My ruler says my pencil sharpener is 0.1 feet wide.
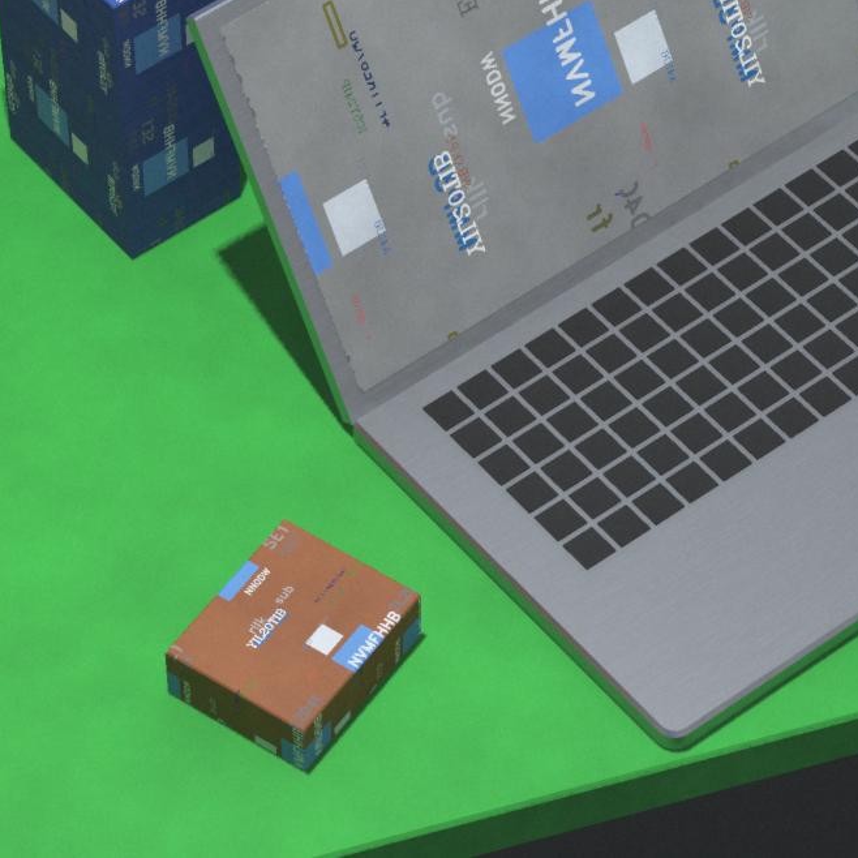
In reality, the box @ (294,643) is 0.3 feet wide.
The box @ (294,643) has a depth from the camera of 5.9 feet.
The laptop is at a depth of 6.4 feet.
